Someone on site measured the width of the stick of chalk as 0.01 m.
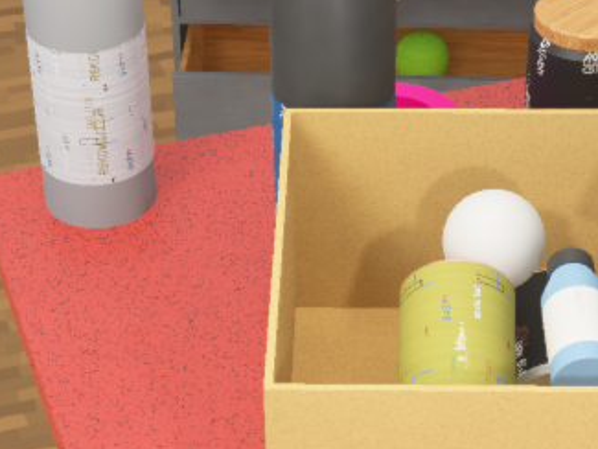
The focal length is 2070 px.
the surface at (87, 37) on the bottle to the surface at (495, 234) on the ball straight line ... 0.36 m
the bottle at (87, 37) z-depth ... 1.5 m
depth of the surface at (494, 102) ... 1.74 m
